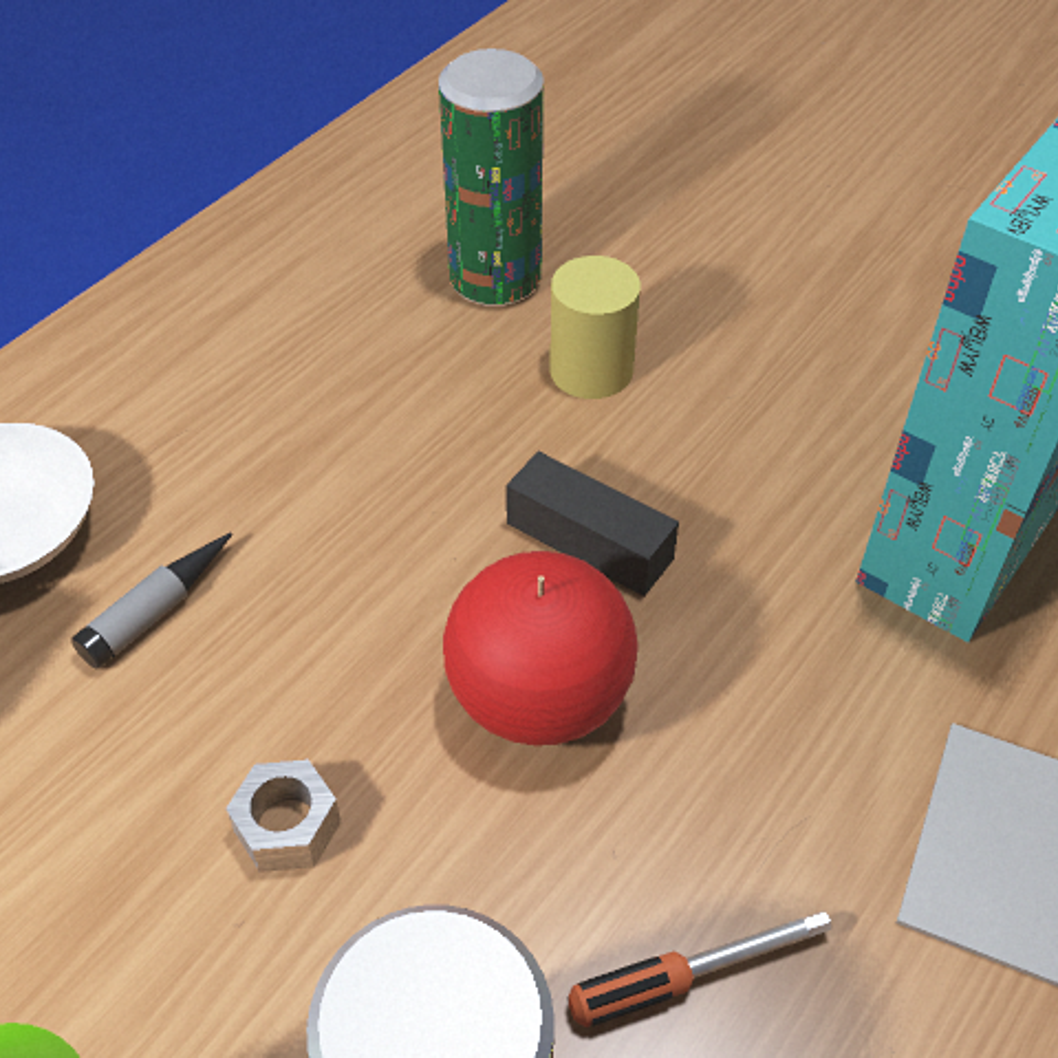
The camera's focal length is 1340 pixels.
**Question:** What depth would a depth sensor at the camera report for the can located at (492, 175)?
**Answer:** I'd say 691mm.

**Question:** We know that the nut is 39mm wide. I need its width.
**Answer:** 39mm, going by the figure you gave.

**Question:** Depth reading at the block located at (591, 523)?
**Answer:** 628mm from the camera.

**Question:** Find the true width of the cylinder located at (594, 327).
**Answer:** 43mm

